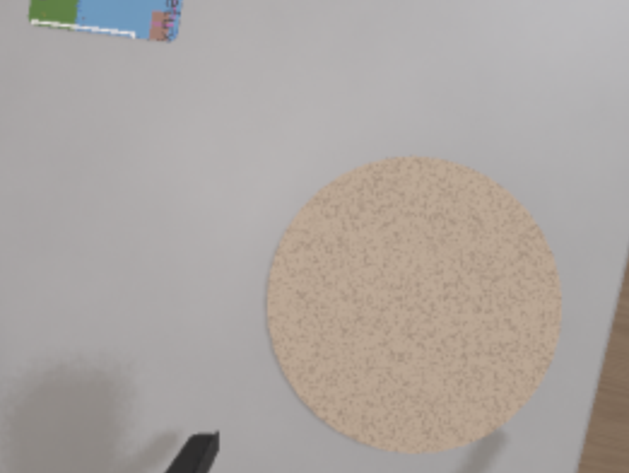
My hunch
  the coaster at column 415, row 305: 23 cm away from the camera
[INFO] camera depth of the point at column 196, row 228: 20.9 cm
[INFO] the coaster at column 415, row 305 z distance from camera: 19.9 cm
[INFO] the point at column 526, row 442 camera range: 20.5 cm
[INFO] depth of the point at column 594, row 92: 18.4 cm
